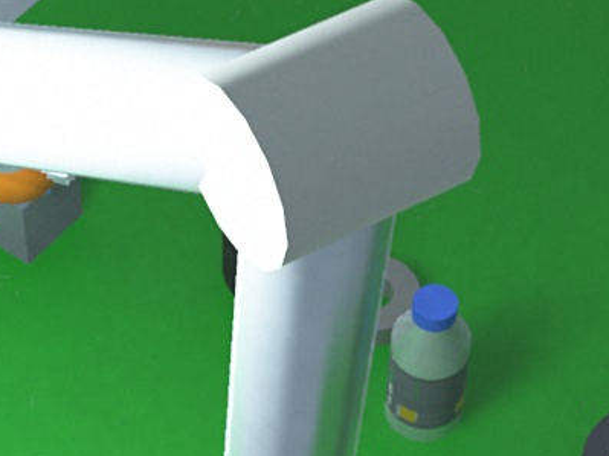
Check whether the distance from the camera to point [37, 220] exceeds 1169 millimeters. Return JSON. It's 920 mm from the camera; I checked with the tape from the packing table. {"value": false}
